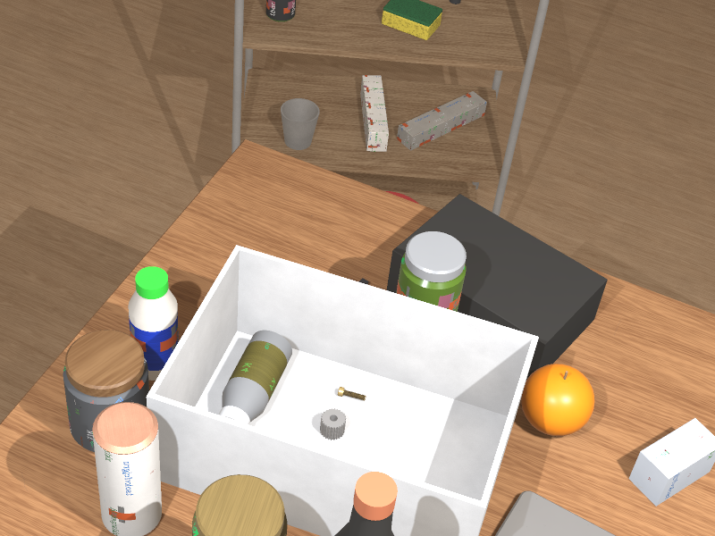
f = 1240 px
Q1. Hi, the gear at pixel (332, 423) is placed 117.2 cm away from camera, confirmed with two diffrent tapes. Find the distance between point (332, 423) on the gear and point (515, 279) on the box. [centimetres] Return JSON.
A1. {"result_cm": 25}

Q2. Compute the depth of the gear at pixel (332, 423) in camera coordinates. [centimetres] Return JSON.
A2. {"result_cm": 117.2}

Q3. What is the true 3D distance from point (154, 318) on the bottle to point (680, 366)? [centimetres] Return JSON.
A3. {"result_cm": 54.7}

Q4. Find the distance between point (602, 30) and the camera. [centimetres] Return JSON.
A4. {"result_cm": 327.4}

